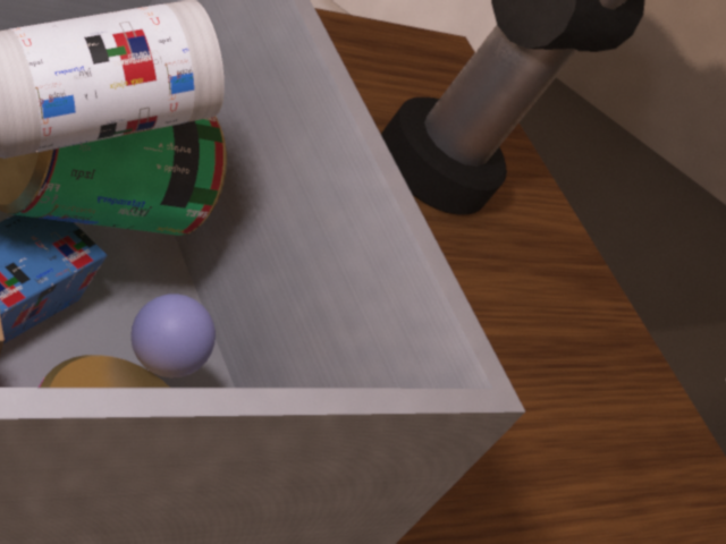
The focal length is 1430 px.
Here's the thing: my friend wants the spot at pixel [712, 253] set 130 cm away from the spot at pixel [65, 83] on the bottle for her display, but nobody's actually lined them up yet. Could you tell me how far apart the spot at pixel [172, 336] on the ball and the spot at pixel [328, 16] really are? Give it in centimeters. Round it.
50 cm
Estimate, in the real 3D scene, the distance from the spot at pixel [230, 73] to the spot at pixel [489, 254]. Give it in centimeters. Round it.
29 cm
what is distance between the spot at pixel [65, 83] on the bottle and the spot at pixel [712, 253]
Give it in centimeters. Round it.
262 cm
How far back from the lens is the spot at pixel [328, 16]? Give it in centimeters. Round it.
114 cm
